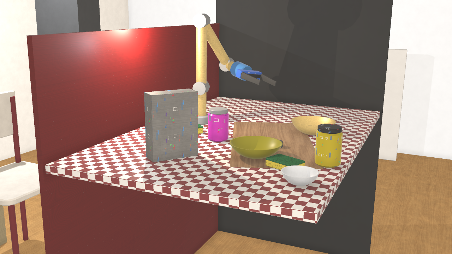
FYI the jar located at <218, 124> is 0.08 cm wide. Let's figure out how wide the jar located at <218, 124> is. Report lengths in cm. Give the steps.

0.08 cm can't be right, so I'll go by the picture.
Distance from the camera ≈ 177.5 cm
Opposite edges: (207, 124), (228, 124)
Span in pixels = 228 - 207 = 21 px
Focal length ≈ 480 px
True span = distance from the camera · span in pixels / focal length = 177.5 · 21 / 480 = 7.8 cm
